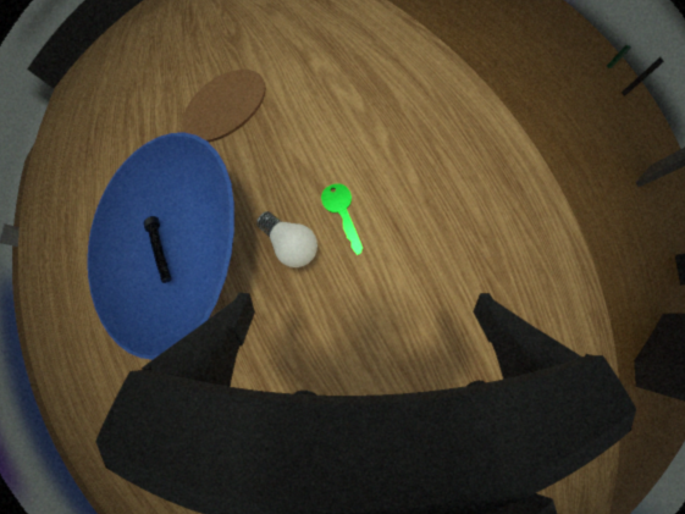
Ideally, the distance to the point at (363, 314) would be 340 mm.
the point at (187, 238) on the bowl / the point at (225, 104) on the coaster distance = 134 mm.
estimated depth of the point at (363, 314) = 170 mm.
